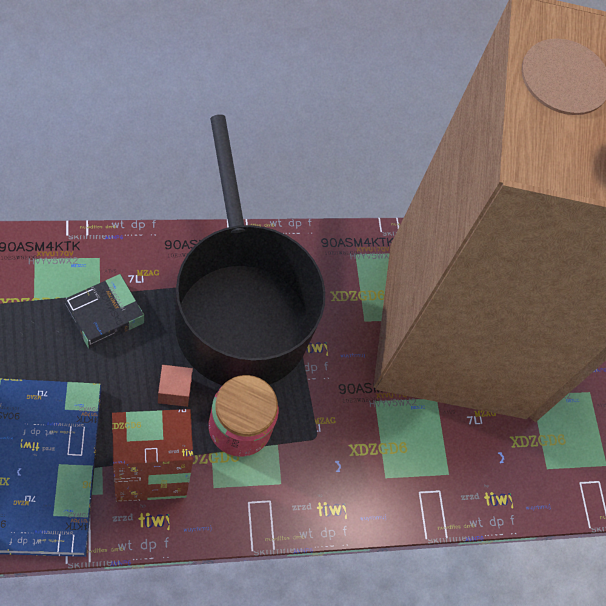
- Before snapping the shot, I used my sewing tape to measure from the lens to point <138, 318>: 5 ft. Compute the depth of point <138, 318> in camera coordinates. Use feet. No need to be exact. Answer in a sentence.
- Relative to the camera, point <138, 318> sits at a depth of 5 ft.
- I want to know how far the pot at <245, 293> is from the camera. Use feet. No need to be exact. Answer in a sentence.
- Relative to the camera, the pot at <245, 293> sits at a depth of 5 ft.
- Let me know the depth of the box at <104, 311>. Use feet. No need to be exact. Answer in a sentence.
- Seen from the camera, the box at <104, 311> lies at a depth of 5 ft.
